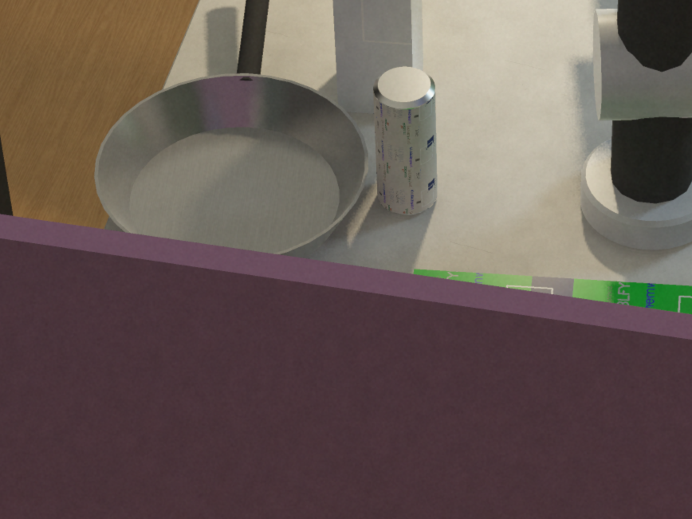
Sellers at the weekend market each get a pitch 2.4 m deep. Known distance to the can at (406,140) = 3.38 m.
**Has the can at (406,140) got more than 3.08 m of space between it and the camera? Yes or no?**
yes

